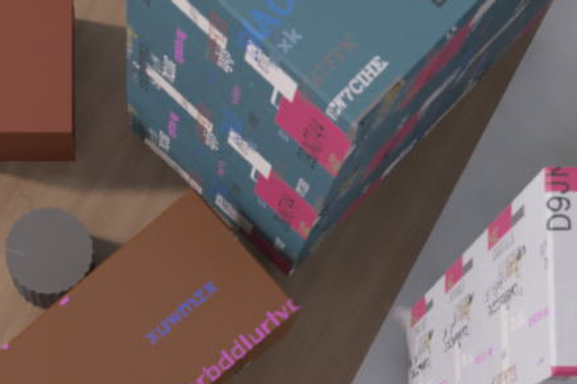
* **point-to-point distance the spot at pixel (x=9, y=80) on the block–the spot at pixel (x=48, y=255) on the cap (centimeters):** 4.5
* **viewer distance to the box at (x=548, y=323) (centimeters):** 34.4
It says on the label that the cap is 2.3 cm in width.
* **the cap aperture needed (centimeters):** 2.3
